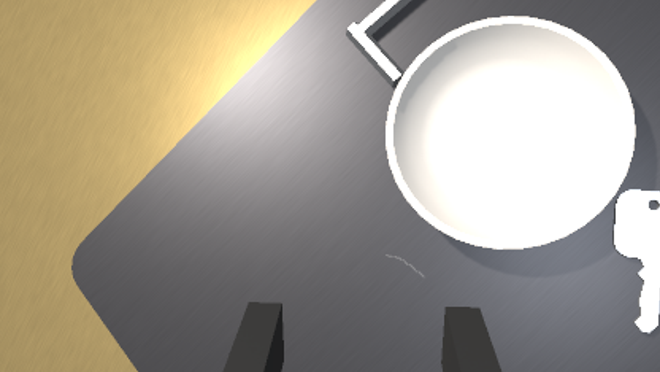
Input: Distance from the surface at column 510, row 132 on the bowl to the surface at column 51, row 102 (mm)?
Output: 1138 millimetres
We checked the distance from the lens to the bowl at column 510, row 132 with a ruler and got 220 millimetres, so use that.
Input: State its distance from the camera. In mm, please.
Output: 220 millimetres
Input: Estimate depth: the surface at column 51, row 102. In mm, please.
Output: 1141 millimetres
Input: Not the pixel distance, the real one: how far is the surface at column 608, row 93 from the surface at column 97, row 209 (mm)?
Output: 1023 millimetres
